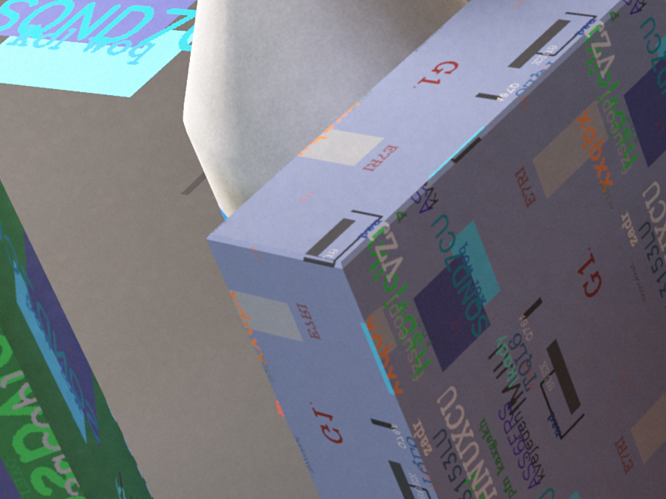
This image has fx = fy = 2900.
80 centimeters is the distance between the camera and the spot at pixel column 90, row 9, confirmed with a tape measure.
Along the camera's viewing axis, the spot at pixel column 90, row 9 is 80 centimeters out.
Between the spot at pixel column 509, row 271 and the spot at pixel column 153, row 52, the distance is 36 centimeters.
